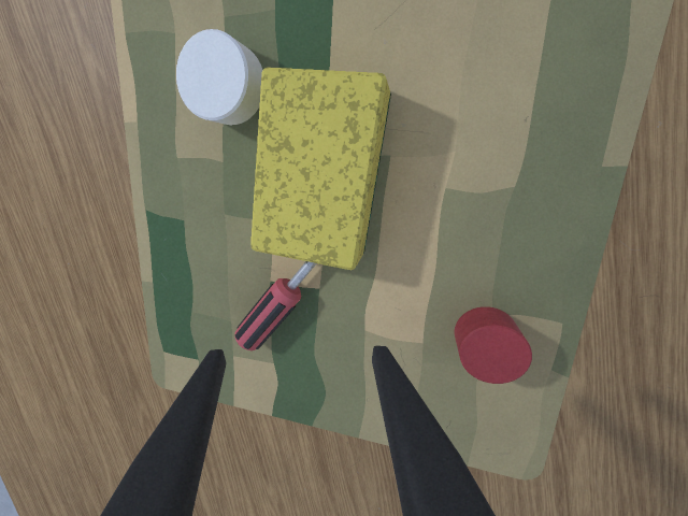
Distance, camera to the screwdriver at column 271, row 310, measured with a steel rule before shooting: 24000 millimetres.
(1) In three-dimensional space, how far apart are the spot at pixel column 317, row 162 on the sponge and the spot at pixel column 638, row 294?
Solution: Approximately 199 millimetres.
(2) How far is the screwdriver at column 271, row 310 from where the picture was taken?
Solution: That 24000 millimetres doesn't fit this picture. I'd estimate 235 millimetres.
